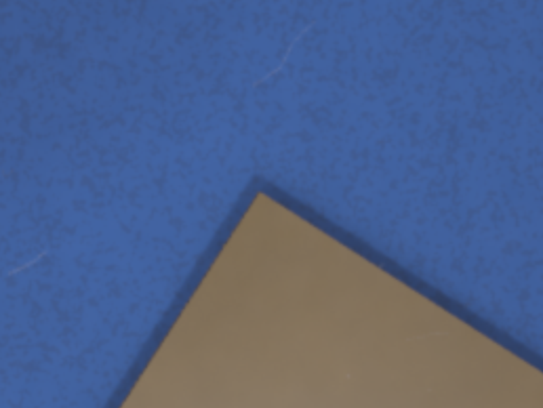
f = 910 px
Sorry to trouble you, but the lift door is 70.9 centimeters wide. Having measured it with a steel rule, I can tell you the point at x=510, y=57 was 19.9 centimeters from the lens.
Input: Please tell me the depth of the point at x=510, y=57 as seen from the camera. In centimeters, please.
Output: Depth: 19.9 centimeters.
